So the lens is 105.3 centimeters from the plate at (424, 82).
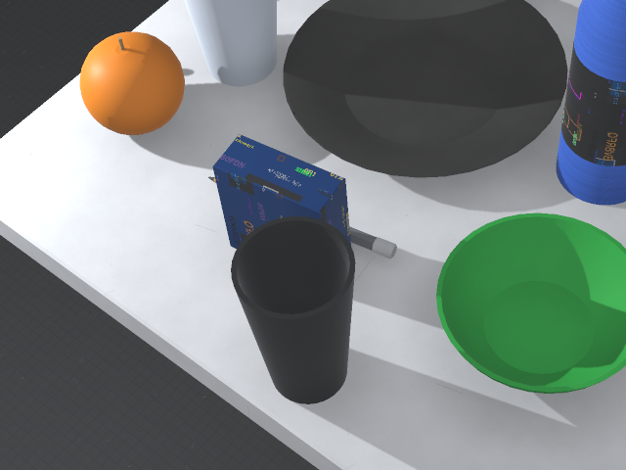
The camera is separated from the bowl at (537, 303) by 90.6 centimeters.
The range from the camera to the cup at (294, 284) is 85.3 centimeters.
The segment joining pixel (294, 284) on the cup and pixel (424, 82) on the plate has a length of 28.9 centimeters.
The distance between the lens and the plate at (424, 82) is 105.3 centimeters.
